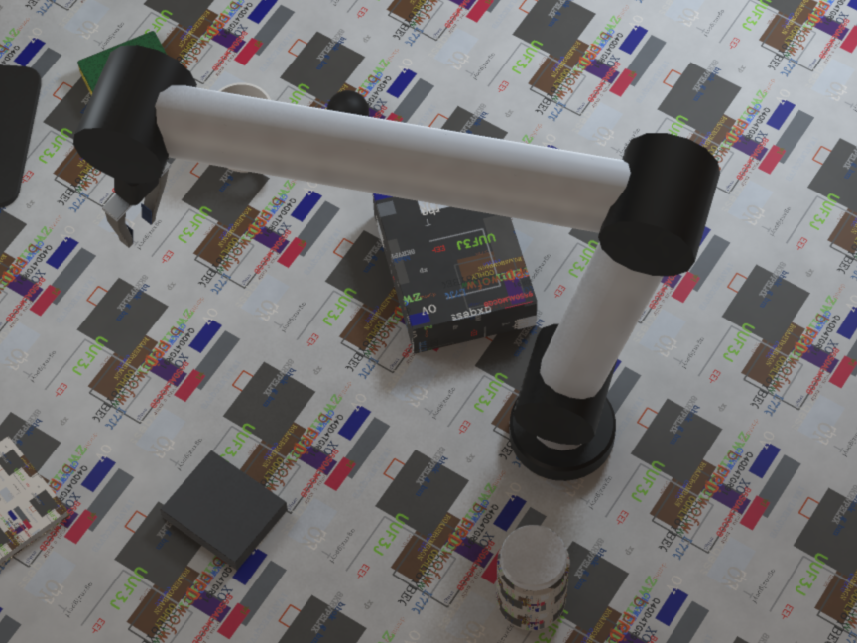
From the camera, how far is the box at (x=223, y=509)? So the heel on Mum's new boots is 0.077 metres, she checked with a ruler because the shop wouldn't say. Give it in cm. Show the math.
True size ≈ 12.1 cm
Opposite edges: (184, 481), (263, 537)
Size in the image = √((263 − 184)² + (537 − 481)²) = 97 px
Focal length ≈ 2320 px
Distance from the camera = focal length × true size ÷ size in the image = 2320 × 12.1 ÷ 97 = 289.4 cm
